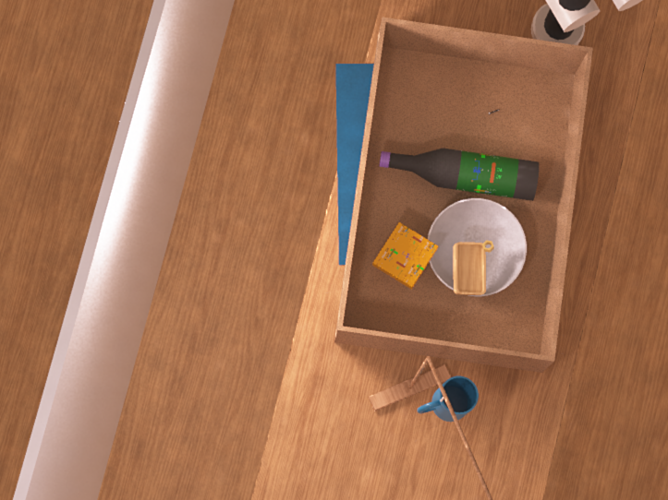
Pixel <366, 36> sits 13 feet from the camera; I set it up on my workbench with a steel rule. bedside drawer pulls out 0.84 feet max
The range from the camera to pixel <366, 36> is 13 feet.
